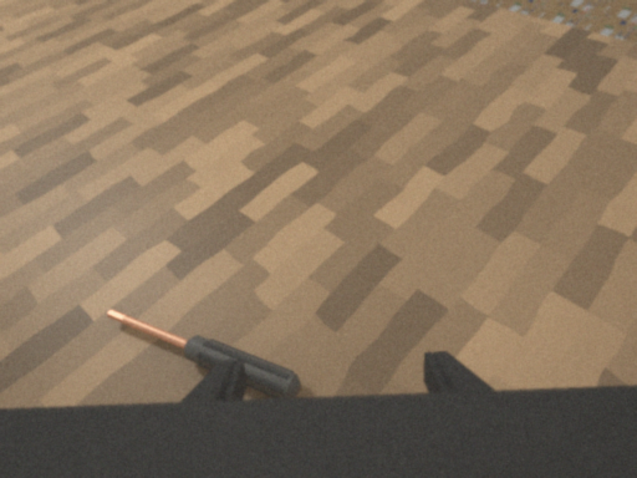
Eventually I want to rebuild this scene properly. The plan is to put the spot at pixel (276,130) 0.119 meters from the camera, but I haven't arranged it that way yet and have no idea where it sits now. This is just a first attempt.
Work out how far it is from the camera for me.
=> I'd say 0.309 meters.
